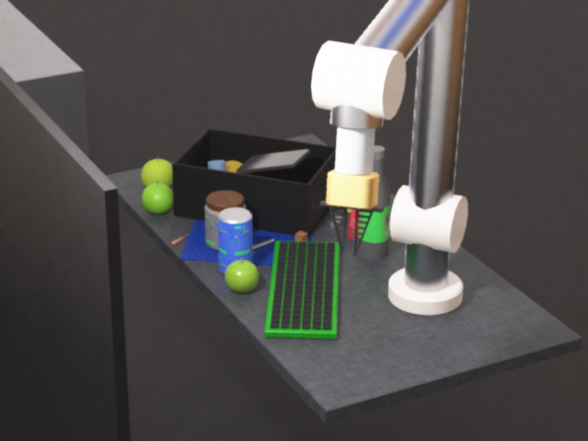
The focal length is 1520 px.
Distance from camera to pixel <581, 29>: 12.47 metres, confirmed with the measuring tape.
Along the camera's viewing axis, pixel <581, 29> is 12.47 metres out.
